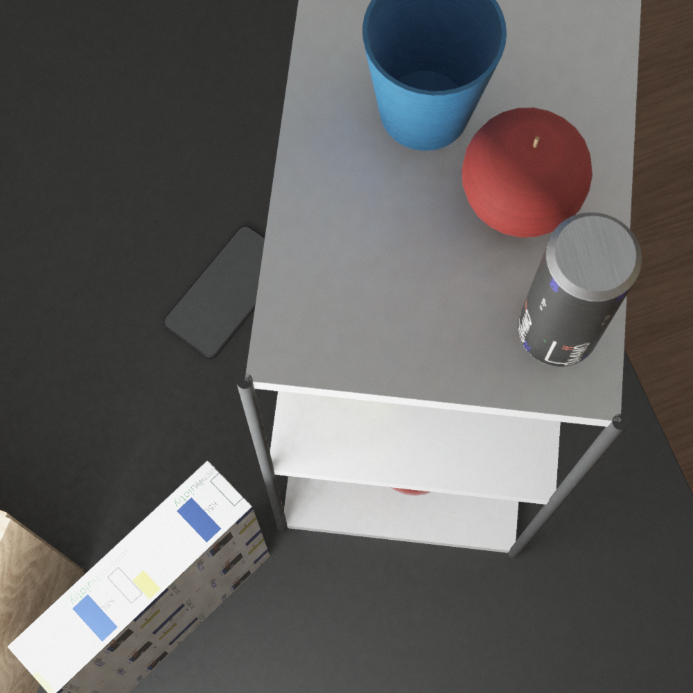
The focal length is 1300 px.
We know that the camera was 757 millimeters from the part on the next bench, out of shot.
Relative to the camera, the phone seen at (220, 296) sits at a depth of 1428 millimeters.
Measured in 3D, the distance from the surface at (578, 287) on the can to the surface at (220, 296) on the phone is 764 millimeters.
